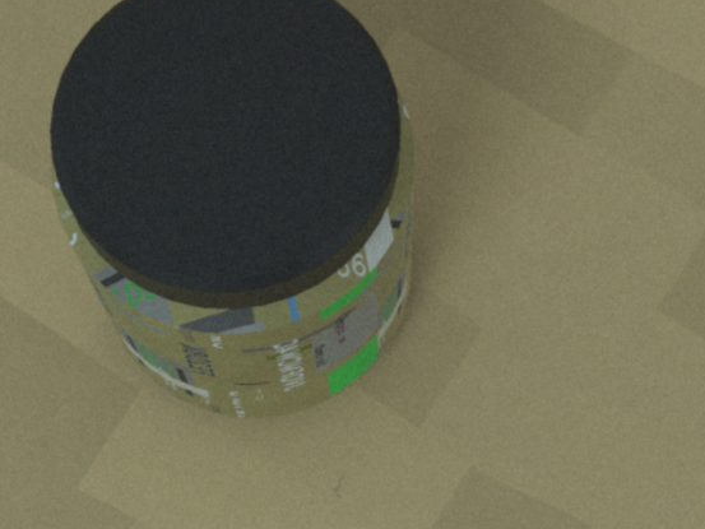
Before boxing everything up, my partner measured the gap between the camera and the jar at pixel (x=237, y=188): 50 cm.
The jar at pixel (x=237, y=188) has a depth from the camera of 50 cm.
